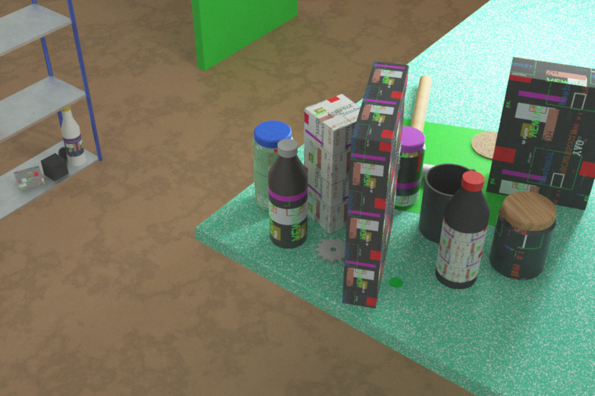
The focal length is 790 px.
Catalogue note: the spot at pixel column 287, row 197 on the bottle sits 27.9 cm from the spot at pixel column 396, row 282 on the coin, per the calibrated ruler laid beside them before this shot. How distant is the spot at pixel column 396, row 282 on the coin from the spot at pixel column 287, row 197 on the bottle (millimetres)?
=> 279 millimeters
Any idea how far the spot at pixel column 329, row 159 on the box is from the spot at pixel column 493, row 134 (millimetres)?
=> ~597 millimeters
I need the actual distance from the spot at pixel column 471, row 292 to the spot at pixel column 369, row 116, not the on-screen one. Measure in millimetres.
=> ~461 millimeters
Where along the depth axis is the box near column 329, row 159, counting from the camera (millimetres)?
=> ~1596 millimeters
